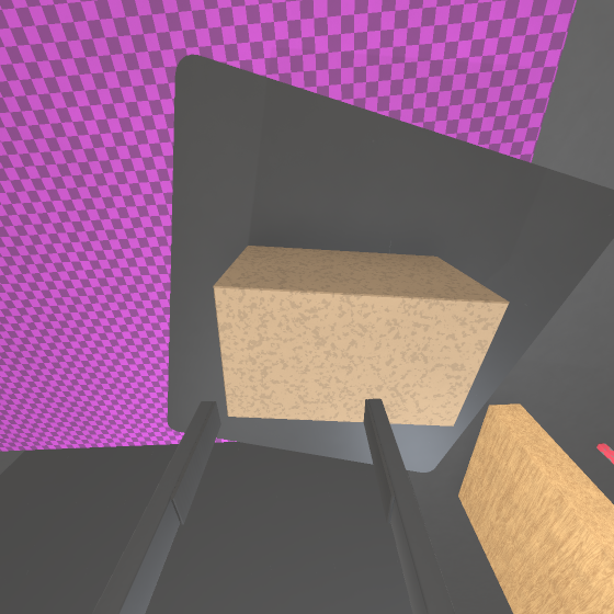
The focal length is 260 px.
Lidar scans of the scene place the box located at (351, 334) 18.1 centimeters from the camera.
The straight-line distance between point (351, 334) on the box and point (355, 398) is 6 centimeters.
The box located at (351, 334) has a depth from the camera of 18.1 centimeters.
